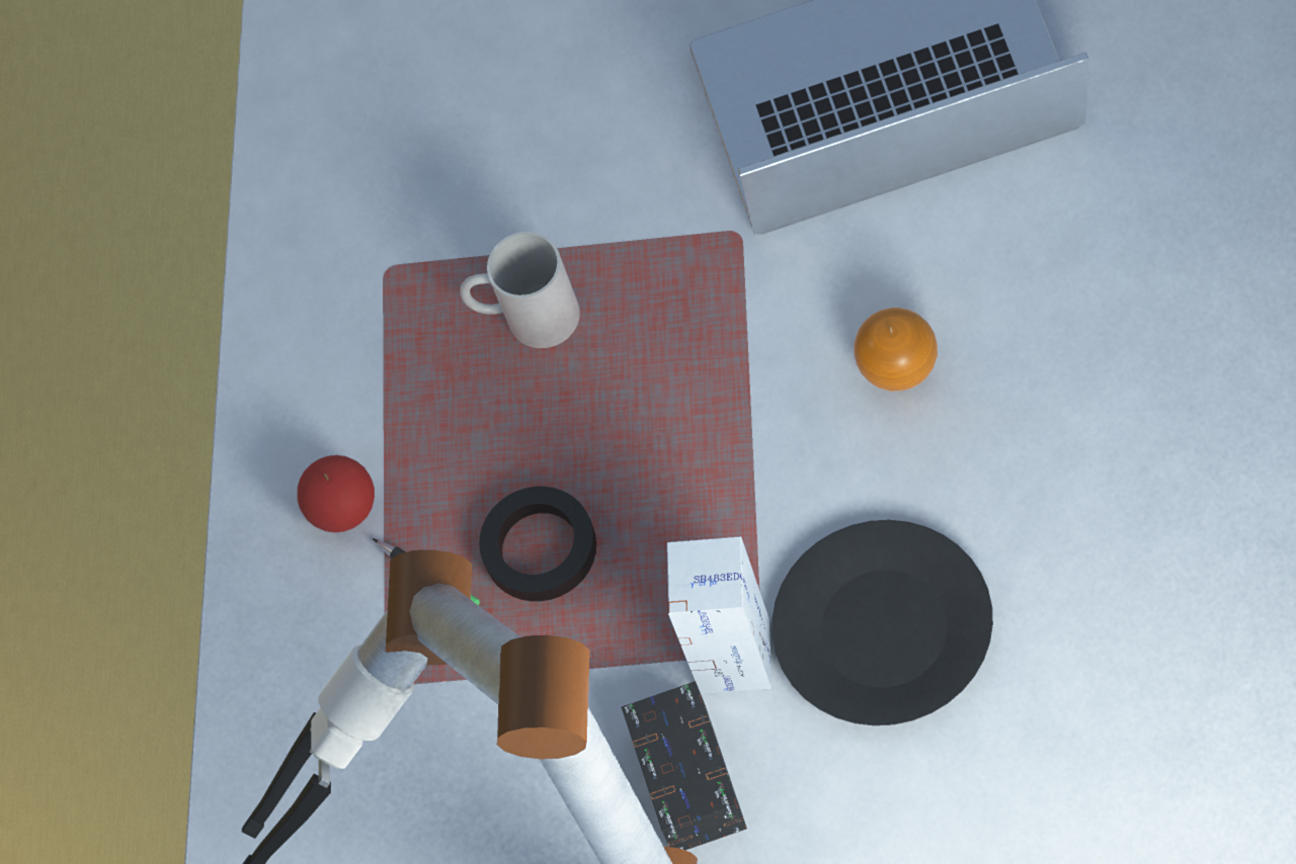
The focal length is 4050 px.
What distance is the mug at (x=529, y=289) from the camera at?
Depth: 4.12 m.
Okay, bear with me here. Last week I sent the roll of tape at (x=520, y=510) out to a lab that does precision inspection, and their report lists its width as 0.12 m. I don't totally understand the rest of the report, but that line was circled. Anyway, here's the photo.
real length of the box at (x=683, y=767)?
0.16 m.
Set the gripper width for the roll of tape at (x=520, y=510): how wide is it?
0.12 m
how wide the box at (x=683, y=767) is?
0.08 m
